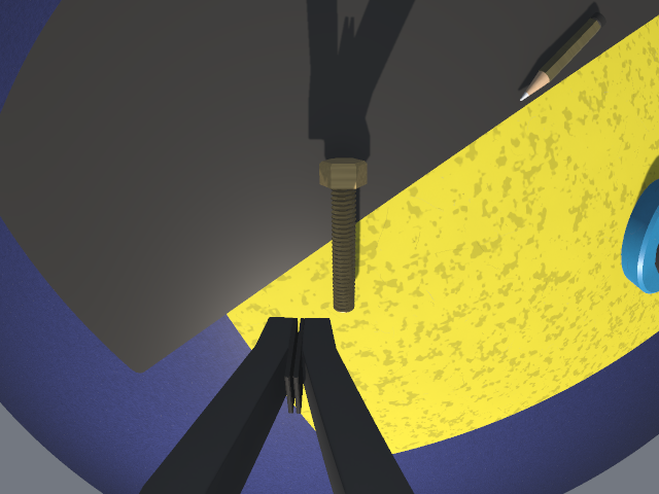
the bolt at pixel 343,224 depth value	14.6 cm
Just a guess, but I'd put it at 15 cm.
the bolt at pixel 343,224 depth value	14.6 cm
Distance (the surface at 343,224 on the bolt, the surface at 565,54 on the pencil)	15 cm
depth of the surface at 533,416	141.1 cm
